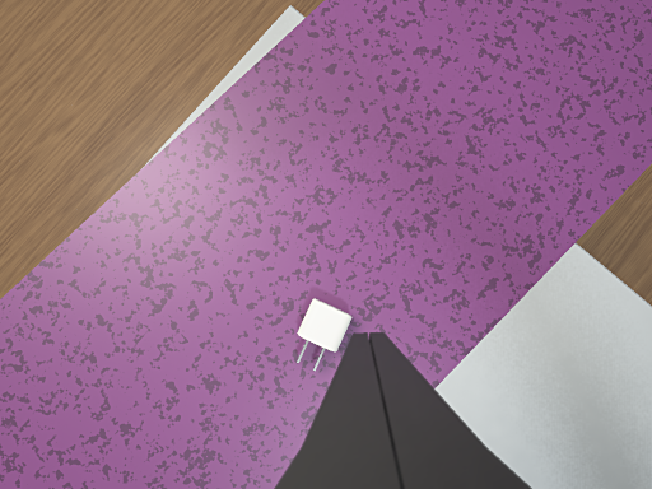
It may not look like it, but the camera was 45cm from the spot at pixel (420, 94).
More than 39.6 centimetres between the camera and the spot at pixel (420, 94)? Yes
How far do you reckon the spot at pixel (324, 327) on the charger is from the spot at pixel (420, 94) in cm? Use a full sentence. A string stretched from the spot at pixel (324, 327) on the charger to the spot at pixel (420, 94) would measure 25.3 centimetres.
